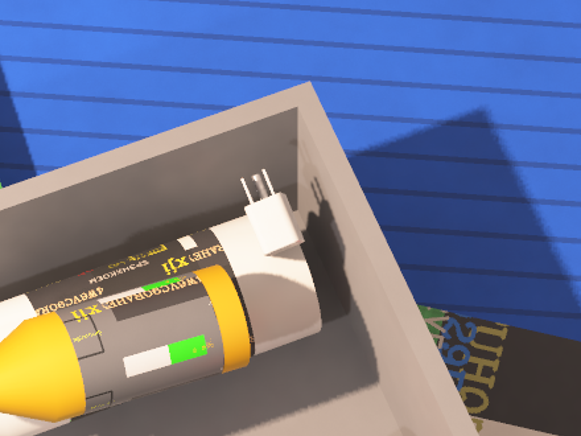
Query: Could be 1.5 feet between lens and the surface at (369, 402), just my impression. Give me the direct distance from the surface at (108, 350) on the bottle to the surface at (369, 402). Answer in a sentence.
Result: From the surface at (108, 350) on the bottle to the surface at (369, 402) it is 0.6 feet.
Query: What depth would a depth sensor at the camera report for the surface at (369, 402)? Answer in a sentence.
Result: Seen from the camera, the surface at (369, 402) lies at a depth of 6.3 feet.
